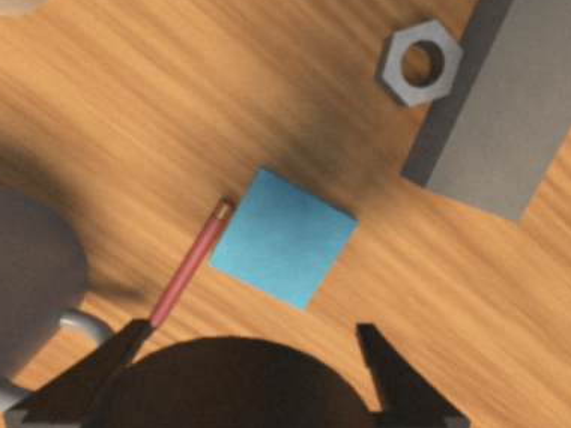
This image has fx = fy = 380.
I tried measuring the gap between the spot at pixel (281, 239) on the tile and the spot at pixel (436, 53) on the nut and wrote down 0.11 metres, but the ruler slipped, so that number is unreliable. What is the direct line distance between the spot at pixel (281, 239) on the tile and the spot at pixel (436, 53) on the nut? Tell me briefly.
Straight line: 0.115 metres.
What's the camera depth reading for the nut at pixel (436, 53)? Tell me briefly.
Close to 0.178 metres.
